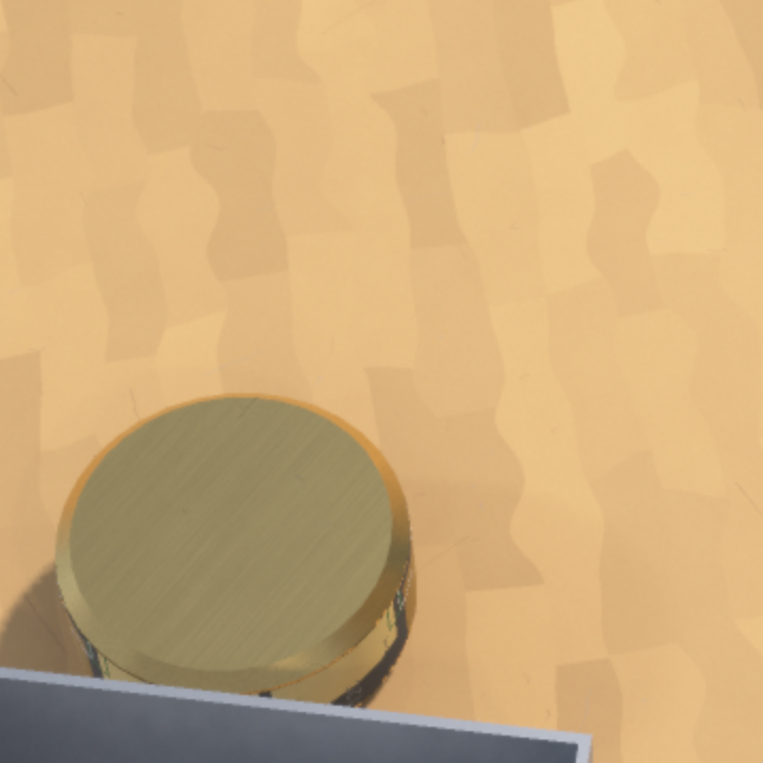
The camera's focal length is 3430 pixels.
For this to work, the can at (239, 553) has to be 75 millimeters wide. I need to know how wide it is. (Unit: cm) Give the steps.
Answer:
Distance from the camera ~ 81.6 cm
Endpoints: (60, 522), (412, 562)
Size in pixels = sqrt((412 - 60)**2 + (562 - 522)**2) = 354 px
True size = distance from the camera * size in pixels / focal length = 81.6 * 354 / 3430 = 8.4 cm
